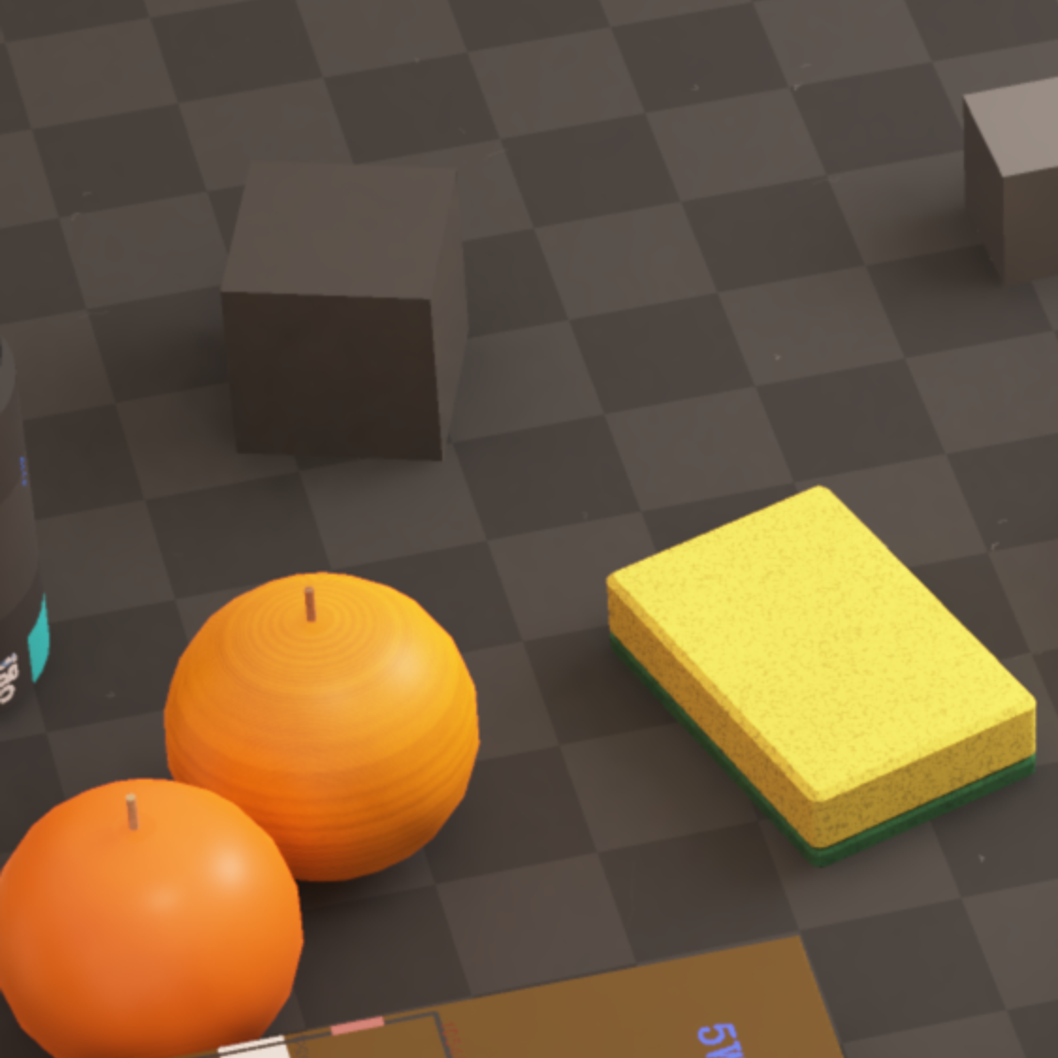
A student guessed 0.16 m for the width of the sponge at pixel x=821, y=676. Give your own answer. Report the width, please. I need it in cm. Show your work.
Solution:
Distance from the camera ≈ 204.3 cm
Endpoints: (722, 766), (919, 583)
Span in the image = sqrt((919 - 722)^2 + (766 - 583)^2) = 269 px
Focal length ≈ 7750 px
Physical span = distance from the camera * span in the image / focal length = 204.3 * 269 / 7750 = 7.1 cm
